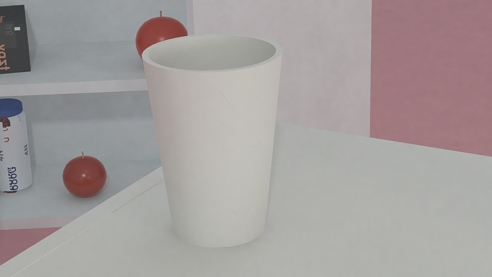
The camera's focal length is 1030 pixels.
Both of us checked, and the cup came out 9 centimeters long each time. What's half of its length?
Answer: 4.5 centimeters
